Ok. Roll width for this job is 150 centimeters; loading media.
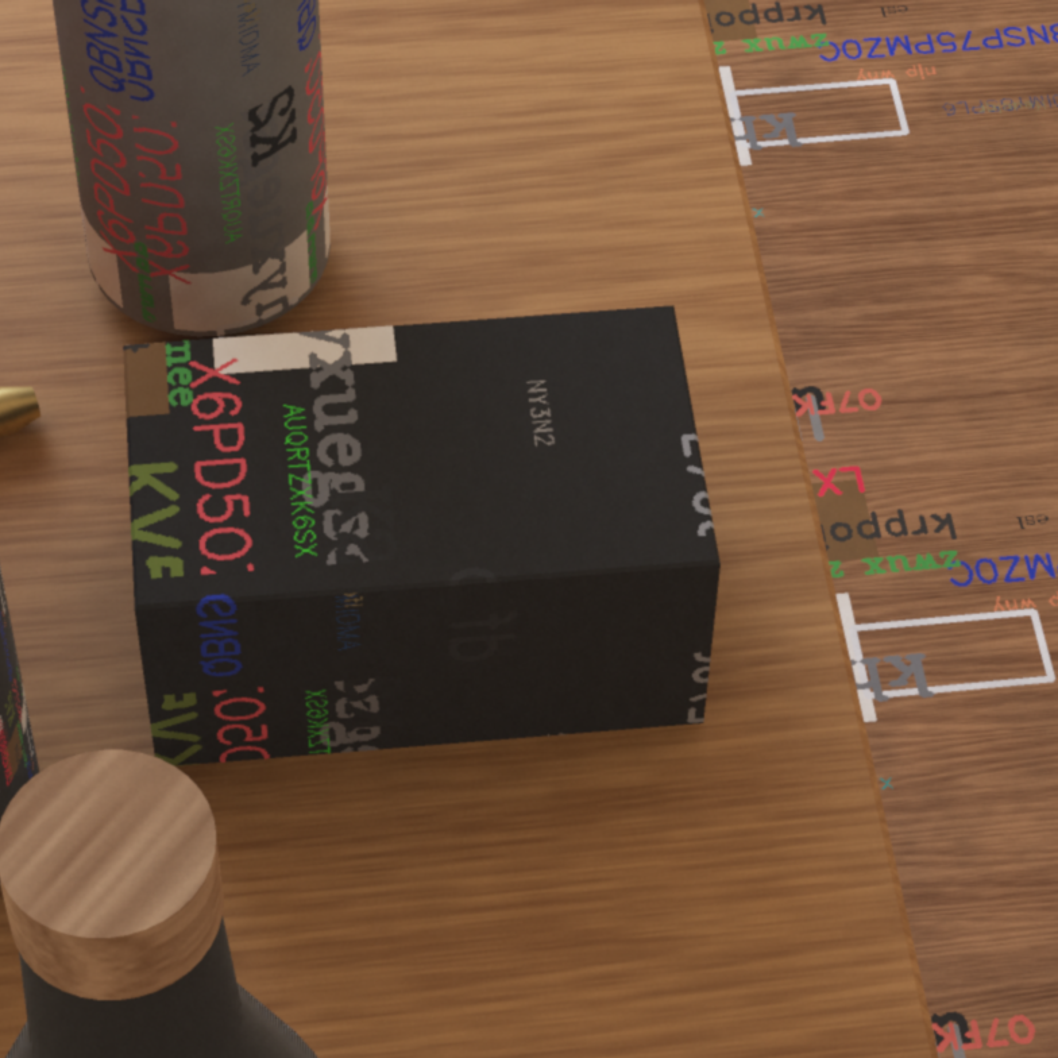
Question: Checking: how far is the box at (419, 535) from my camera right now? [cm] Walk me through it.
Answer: Real size ≈ 12.2 cm
Opposite edges: (133, 556), (710, 512)
Size in the image = √((710 - 133)² + (556 - 512)²) = 579 px
Focal length ≈ 3240 px
Depth = focal length × real size / size in the image = 3240 × 12.2 / 579 = 68.3 cm
